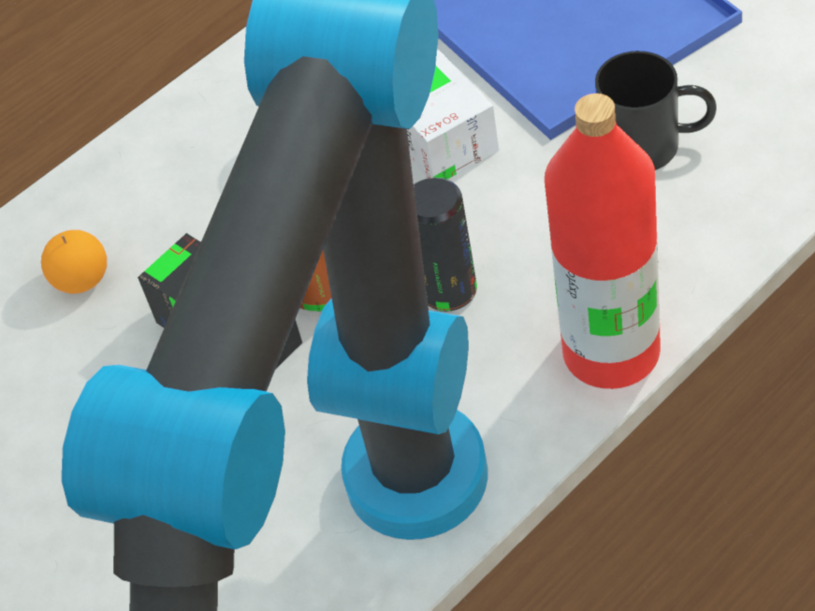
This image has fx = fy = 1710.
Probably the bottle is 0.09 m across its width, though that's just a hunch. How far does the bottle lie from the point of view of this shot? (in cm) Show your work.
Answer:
Physical size ≈ 8.4 cm
Opposite edges: (551, 246), (656, 235)
Apparent size = sqrt((656 - 551)^2 + (246 - 235)^2) = 106 px
Distance = focal length * physical size / apparent size = 1710 * 8.4 / 106 = 135.5 cm
